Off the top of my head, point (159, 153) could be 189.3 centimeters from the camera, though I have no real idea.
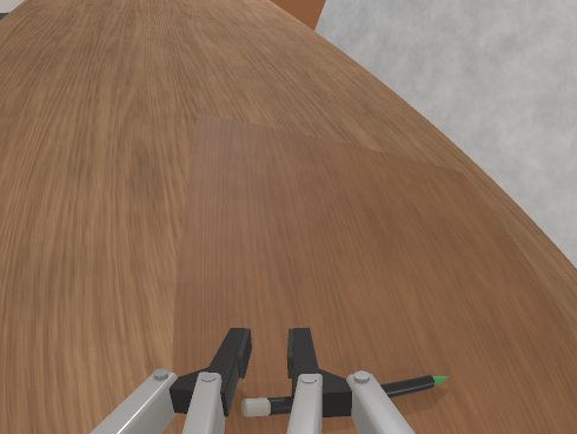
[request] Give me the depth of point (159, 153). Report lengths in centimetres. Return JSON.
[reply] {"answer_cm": 23}
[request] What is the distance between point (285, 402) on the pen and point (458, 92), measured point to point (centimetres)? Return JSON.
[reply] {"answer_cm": 67.9}
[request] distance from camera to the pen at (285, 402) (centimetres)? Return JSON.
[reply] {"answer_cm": 12.7}
